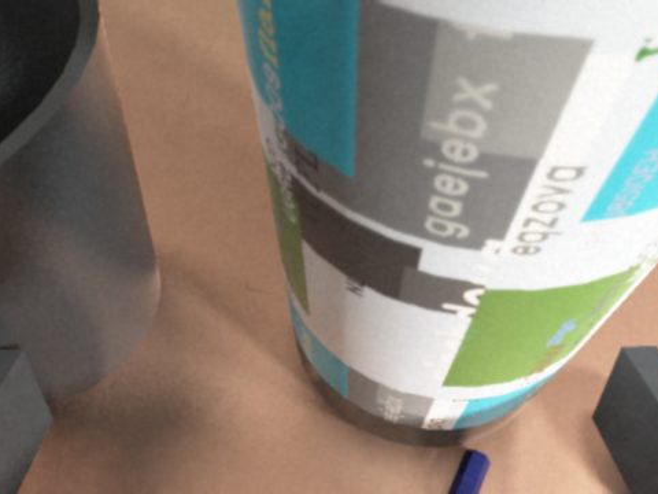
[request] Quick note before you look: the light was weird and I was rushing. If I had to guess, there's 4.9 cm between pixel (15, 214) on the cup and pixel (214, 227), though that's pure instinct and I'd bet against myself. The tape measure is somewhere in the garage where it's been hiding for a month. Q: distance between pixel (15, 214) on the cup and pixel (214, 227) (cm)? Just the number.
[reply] 8.3
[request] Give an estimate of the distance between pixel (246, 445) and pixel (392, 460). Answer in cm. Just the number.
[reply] 3.3
